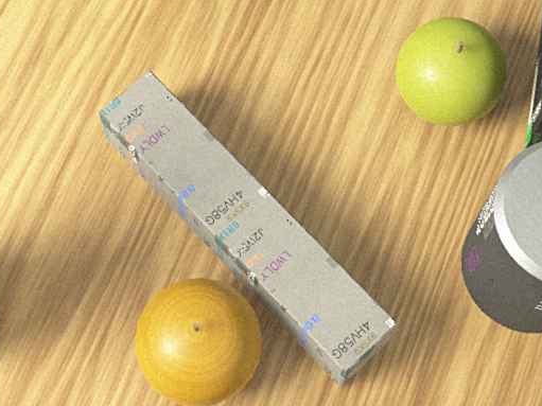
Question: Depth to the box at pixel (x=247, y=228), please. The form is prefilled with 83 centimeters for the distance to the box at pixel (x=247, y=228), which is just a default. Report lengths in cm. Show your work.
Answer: True size ≈ 19.2 cm
Endpoints: (117, 97), (370, 357)
Apparent size = √((370 − 117)² + (357 − 97)²) = 363 px
Focal length ≈ 1260 px
Depth = focal length × true size / apparent size = 1260 × 19.2 / 363 = 66.6 cm
